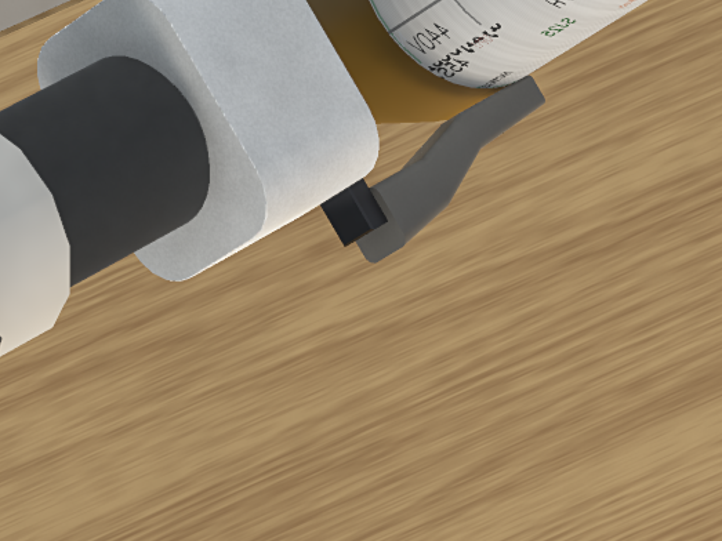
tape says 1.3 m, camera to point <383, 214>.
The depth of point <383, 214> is 1.3 m.
